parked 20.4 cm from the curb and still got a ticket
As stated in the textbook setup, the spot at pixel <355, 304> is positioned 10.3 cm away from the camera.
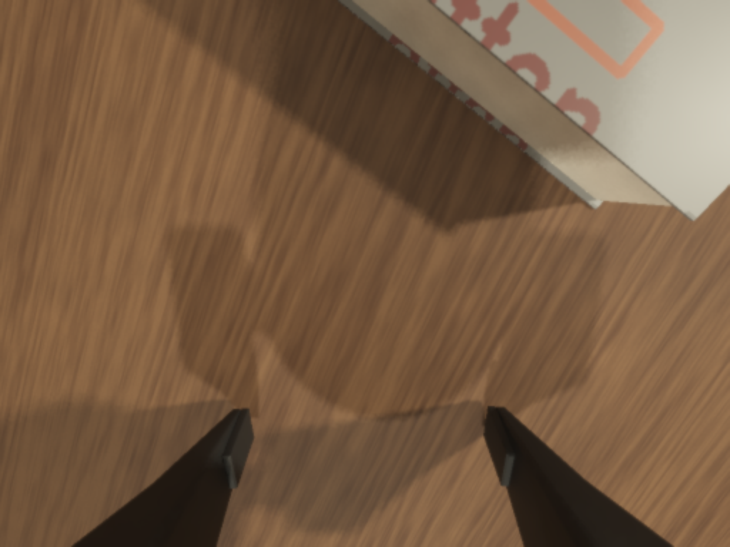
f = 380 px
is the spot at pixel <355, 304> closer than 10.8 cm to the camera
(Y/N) Y
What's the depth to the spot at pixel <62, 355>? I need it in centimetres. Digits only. 11.1
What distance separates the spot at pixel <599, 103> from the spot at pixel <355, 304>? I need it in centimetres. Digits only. 6.8
